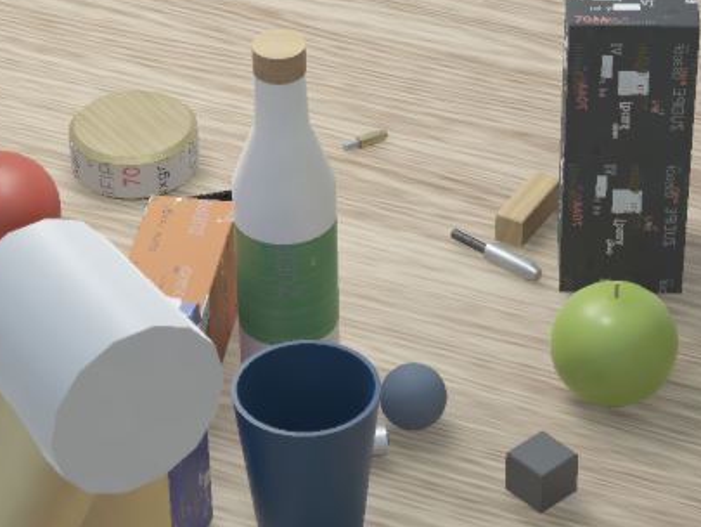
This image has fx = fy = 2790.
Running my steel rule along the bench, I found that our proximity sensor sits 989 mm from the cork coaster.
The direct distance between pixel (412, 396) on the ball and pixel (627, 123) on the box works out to 211 mm.
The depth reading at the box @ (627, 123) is 1663 mm.
